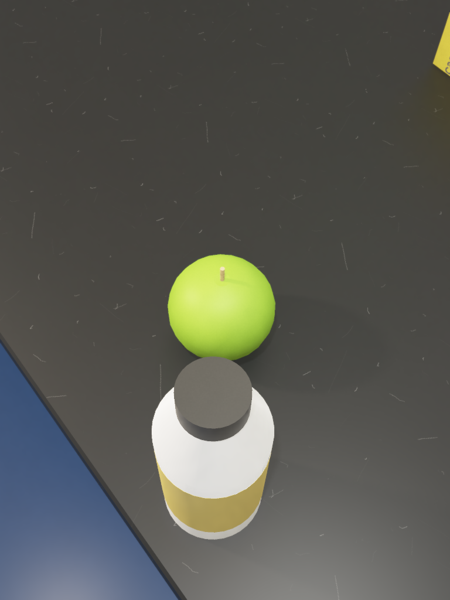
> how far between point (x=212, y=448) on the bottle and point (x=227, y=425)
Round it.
Approx. 2 cm
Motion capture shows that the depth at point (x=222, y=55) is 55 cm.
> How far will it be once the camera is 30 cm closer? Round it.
25 cm
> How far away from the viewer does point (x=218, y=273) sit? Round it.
Approx. 36 cm
